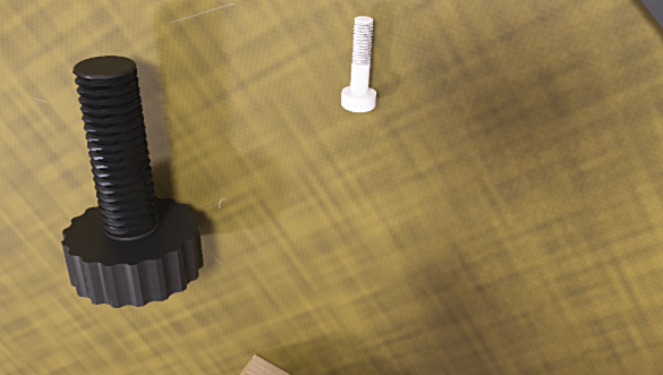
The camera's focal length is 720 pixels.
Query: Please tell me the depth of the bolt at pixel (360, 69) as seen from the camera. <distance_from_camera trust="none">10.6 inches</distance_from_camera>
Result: 9.2 inches
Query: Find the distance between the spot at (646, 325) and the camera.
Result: 10.4 inches
